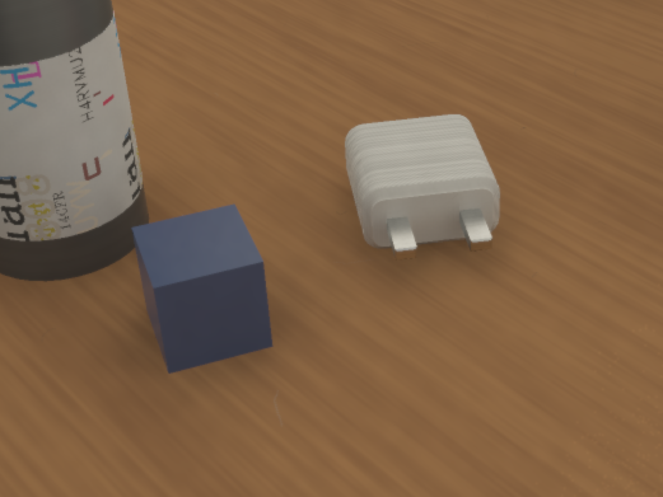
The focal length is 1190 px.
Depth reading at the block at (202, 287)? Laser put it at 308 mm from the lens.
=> The distance from the camera to the block at (202, 287) is 308 mm.
